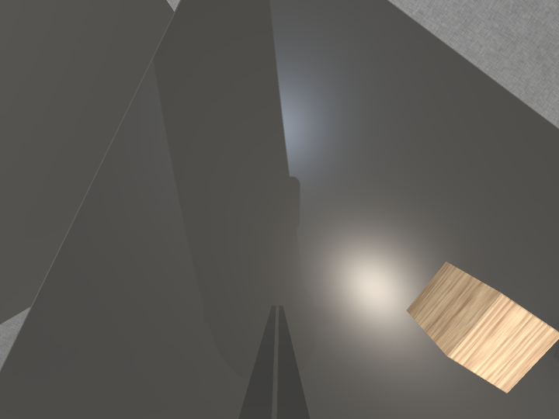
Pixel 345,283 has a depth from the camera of 20.7cm.
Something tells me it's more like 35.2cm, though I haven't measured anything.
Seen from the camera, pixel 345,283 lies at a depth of 20.7cm.
